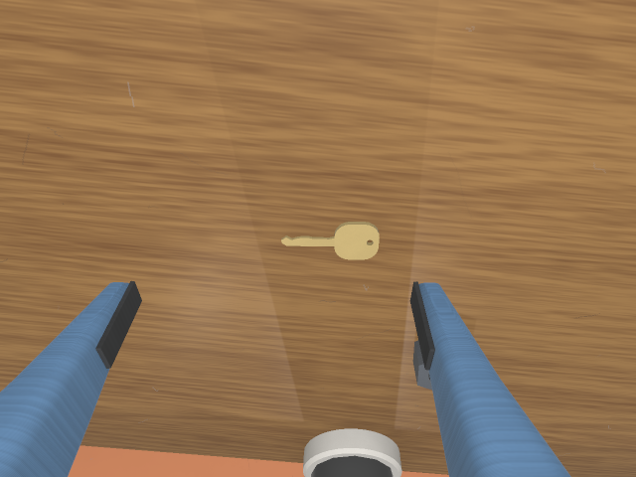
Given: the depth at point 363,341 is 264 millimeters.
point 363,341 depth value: 264 millimeters
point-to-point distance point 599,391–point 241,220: 270 millimeters
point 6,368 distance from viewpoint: 294 millimeters
